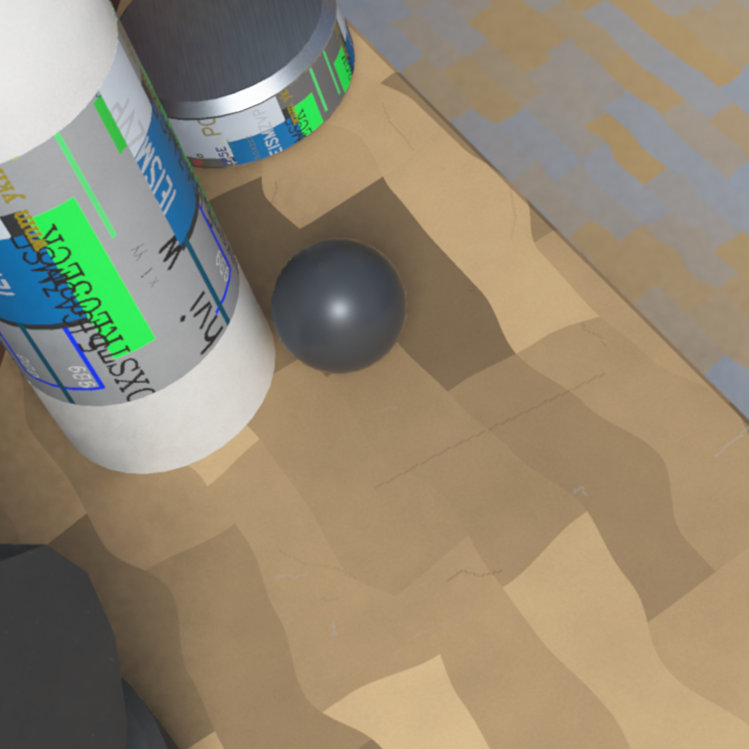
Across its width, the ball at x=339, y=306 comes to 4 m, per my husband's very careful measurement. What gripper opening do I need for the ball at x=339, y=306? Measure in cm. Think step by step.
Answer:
4 m can't be right, so I'll go by the picture.
Distance from the camera ≈ 57.6 cm
Opposite edges: (272, 306), (406, 306)
Size in the image = 406 - 272 = 134 px
Focal length ≈ 1860 px
Physical size = distance from the camera · size in the image / focal length = 57.6 · 134 / 1860 = 4.1 cm
